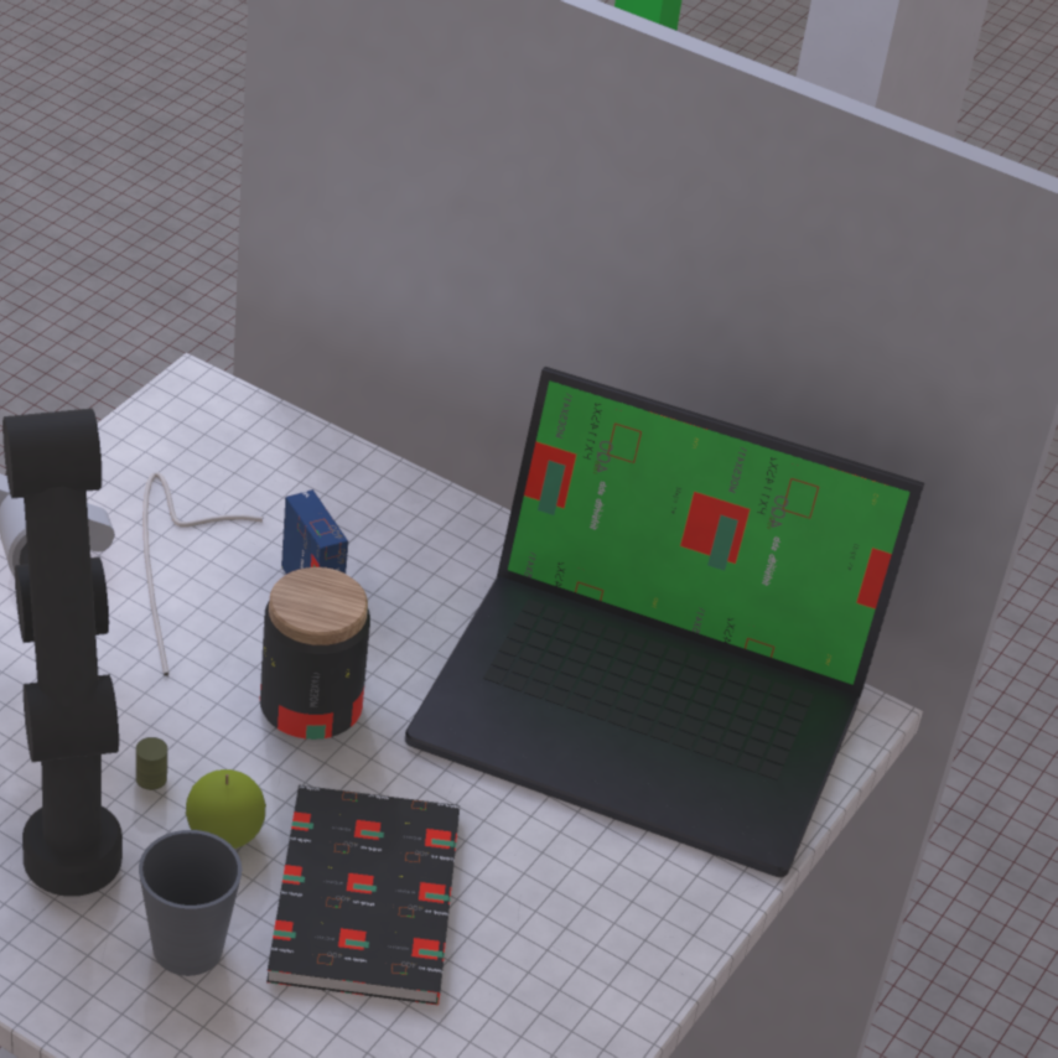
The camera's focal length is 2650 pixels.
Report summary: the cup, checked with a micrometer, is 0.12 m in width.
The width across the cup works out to 0.12 m.
